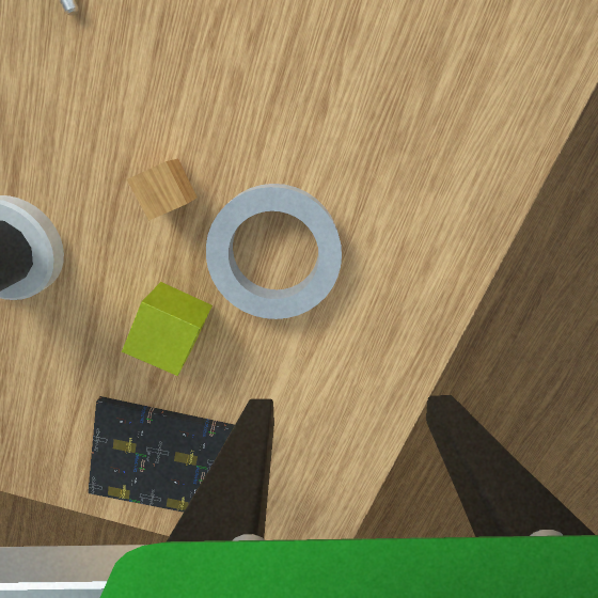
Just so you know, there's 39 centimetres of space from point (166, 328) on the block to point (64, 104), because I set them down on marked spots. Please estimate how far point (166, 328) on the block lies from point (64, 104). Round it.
39 centimetres
